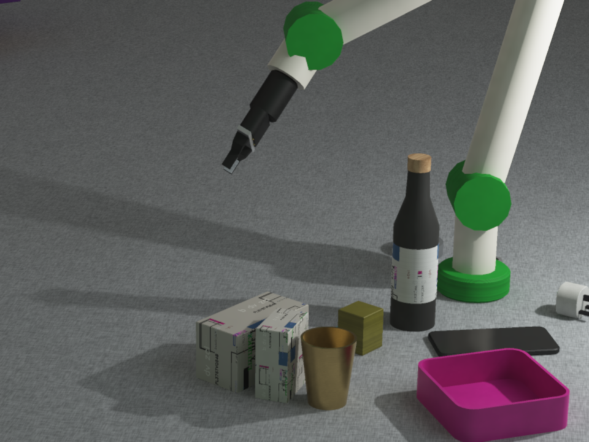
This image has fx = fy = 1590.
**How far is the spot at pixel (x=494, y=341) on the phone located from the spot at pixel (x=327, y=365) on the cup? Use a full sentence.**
Between the spot at pixel (x=494, y=341) on the phone and the spot at pixel (x=327, y=365) on the cup, the distance is 0.3 metres.

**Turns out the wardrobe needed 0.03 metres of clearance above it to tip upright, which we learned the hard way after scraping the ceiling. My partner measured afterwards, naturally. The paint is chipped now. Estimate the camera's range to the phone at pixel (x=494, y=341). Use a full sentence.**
The phone at pixel (x=494, y=341) has a depth from the camera of 2.05 metres.

